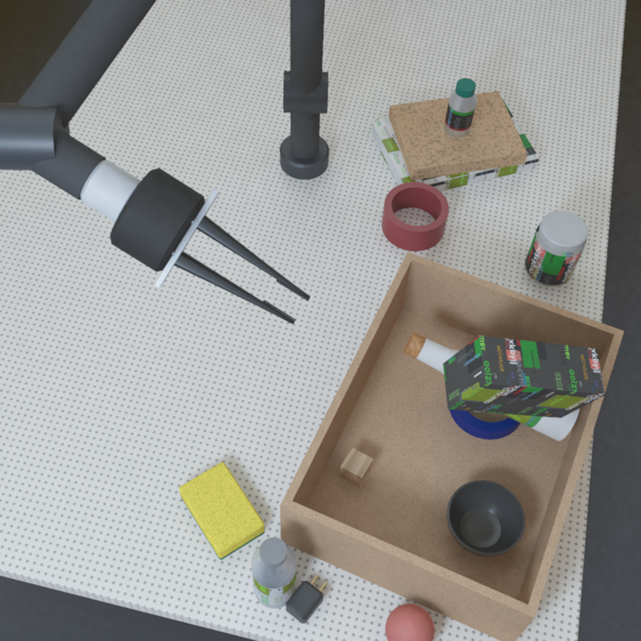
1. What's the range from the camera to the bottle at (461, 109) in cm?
about 138.8 cm
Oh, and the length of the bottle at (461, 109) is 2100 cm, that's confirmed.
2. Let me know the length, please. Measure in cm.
Roughly 9.7 cm. The 2100 cm figure must have the wrong number or unit.
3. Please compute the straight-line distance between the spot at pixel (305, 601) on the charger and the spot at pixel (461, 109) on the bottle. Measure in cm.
about 77.1 cm
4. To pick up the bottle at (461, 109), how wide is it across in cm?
about 4.2 cm
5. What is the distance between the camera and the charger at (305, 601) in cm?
about 105.2 cm
